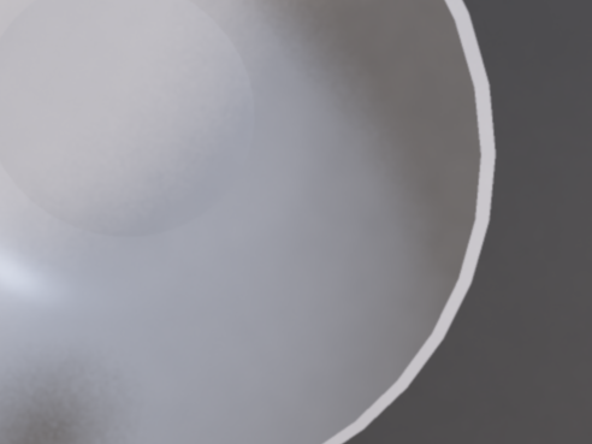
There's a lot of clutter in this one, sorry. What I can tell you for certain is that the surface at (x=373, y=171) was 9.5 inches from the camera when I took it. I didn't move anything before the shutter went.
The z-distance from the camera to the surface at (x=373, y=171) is 9.5 inches.
